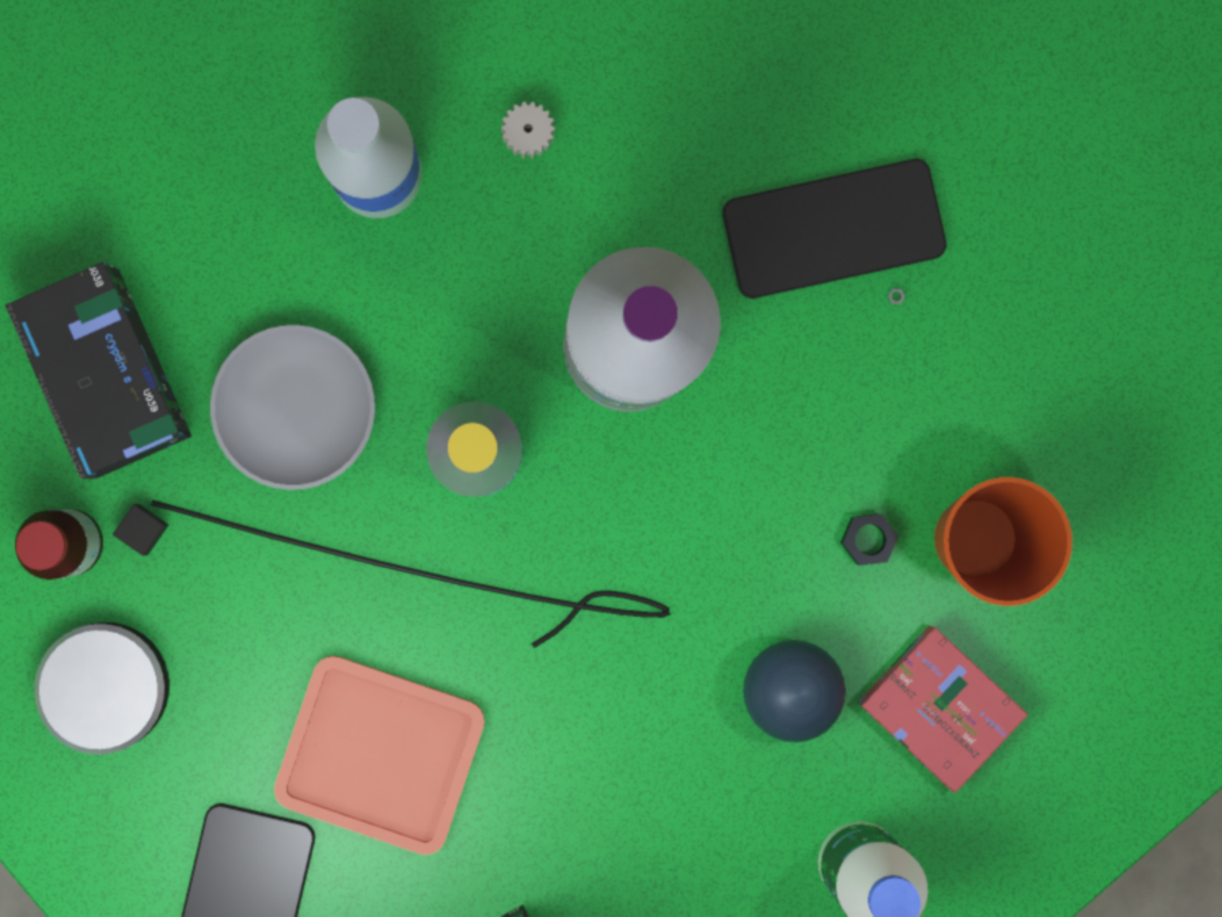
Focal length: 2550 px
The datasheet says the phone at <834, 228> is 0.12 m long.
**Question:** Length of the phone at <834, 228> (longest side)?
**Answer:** 0.12 m.

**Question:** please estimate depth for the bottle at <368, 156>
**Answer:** 1.3 m.

